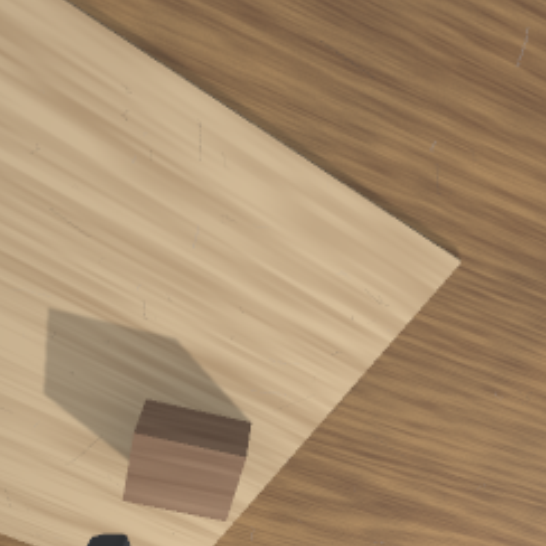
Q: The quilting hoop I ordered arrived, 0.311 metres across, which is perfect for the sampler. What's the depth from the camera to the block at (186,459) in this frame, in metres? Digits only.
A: 0.235
